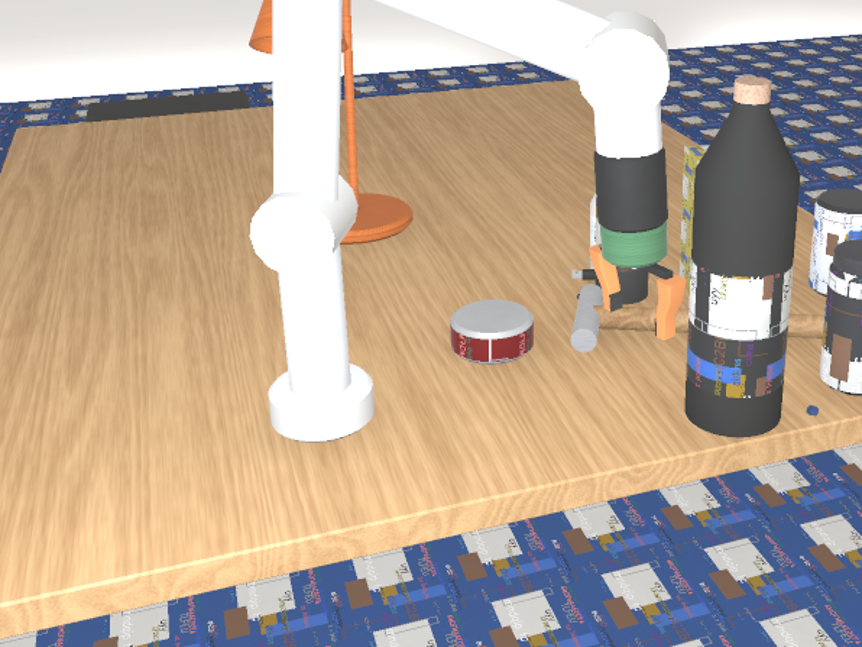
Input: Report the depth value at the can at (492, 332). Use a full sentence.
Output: In camera coordinates, the can at (492, 332) has a depth of 107.3 cm.
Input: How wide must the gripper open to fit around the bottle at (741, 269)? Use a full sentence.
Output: The width across the bottle at (741, 269) works out to 8.6 cm.
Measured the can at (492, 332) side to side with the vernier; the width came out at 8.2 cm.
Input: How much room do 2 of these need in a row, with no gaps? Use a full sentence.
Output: It works out to 16.4 cm.
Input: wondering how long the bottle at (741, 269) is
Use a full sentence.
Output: The longest visible dimension of the bottle at (741, 269) is 31.7 cm.
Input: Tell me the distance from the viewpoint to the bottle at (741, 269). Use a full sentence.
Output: The z-distance from the camera to the bottle at (741, 269) is 90.5 cm.
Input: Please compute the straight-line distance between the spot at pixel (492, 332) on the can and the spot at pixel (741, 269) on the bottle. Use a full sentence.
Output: A straight line from the spot at pixel (492, 332) on the can to the spot at pixel (741, 269) on the bottle would be 28.6 cm long.
